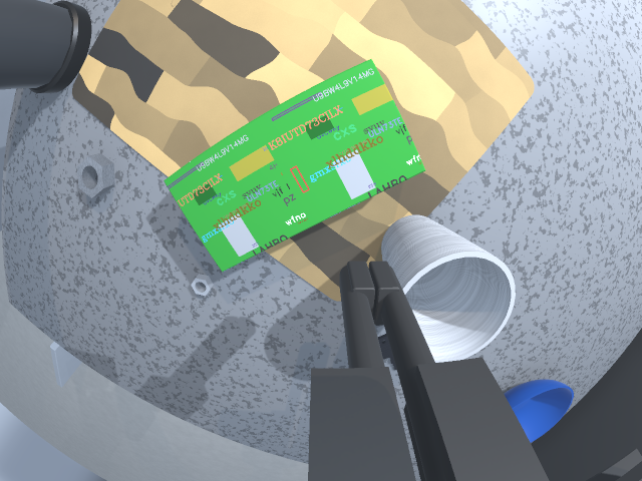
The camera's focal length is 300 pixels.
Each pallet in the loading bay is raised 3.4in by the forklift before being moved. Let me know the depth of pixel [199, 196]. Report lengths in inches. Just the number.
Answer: 6.9
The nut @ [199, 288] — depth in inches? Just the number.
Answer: 9.7
